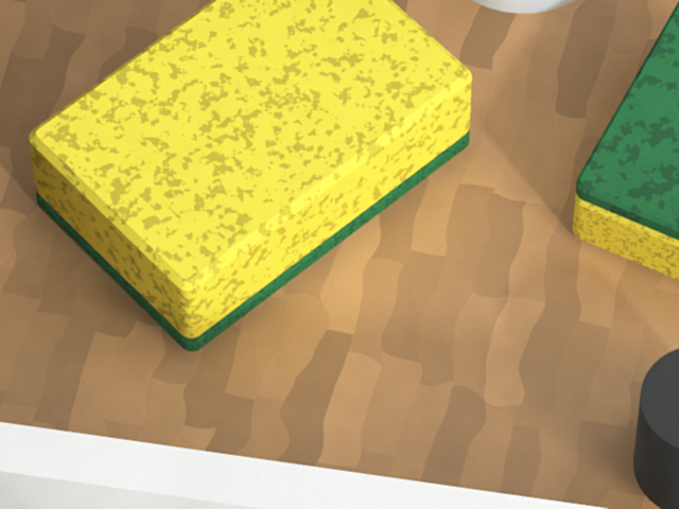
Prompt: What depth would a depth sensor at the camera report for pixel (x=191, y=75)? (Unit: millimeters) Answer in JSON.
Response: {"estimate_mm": 1100}

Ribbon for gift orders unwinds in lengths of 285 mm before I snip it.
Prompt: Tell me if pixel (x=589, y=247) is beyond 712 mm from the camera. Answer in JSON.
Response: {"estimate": true}

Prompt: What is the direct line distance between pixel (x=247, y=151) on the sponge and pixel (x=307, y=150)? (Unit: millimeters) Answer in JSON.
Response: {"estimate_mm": 16}

